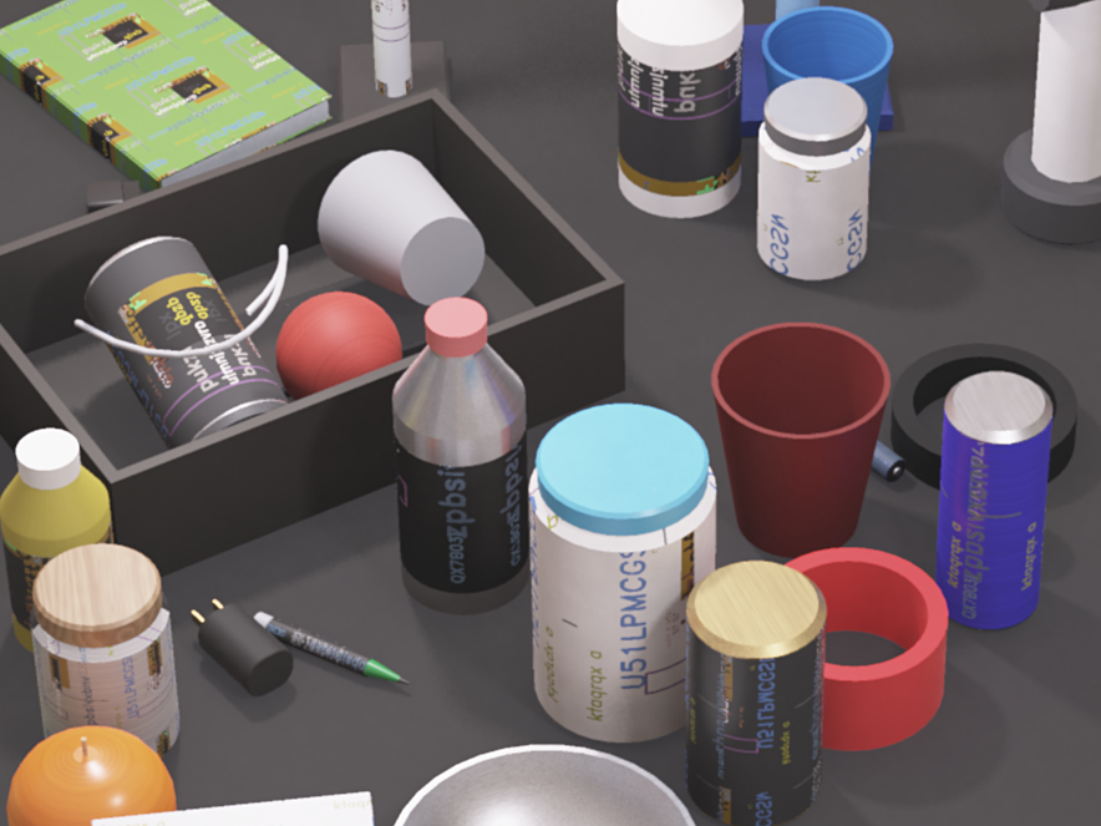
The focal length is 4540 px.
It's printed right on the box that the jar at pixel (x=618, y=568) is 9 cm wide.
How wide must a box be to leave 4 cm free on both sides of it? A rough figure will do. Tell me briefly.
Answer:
That would be 17 cm.
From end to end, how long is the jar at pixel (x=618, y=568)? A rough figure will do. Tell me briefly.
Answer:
18 cm end to end.
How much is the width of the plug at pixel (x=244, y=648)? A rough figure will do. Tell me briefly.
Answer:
3 cm wide.
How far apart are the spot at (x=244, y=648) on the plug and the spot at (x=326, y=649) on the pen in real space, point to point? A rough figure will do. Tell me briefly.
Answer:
I get 5 cm.
